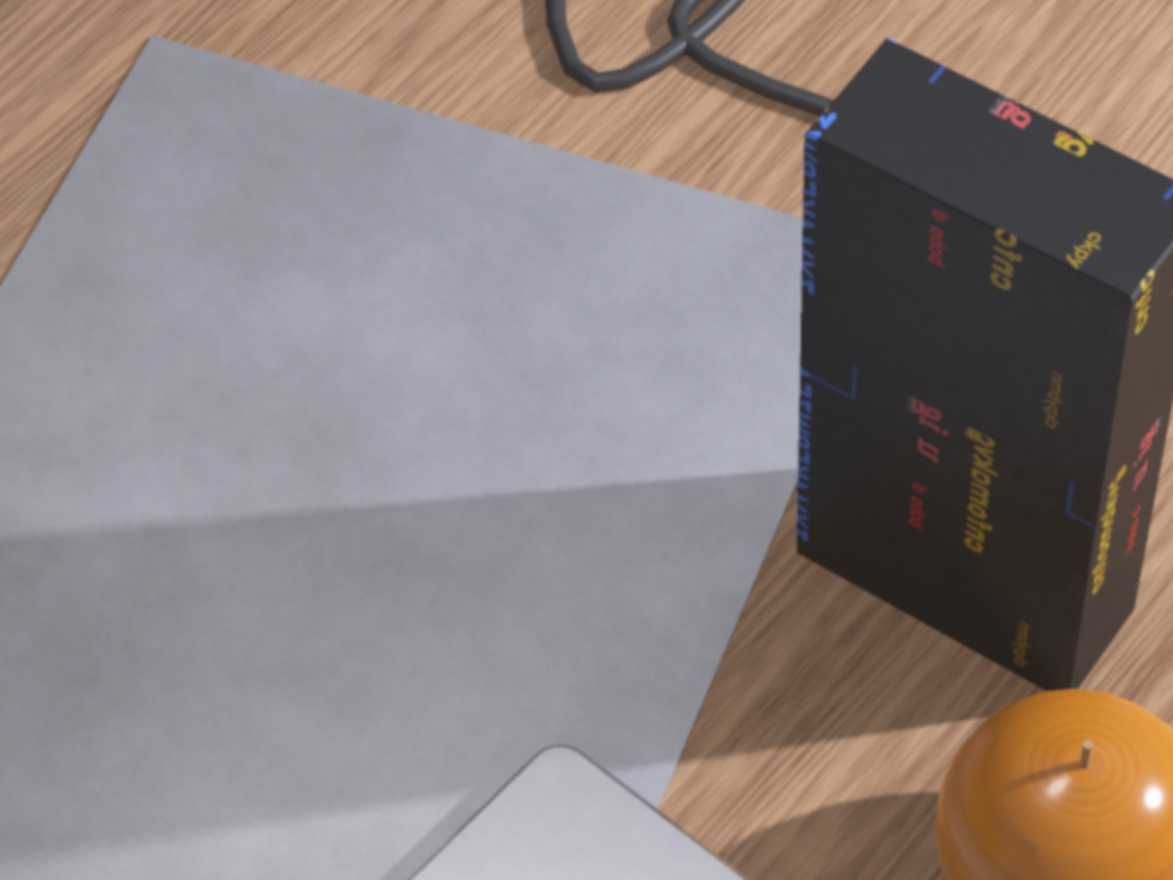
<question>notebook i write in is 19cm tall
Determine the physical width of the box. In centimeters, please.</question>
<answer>9.6cm.</answer>
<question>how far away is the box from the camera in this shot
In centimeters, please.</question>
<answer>79.1cm.</answer>
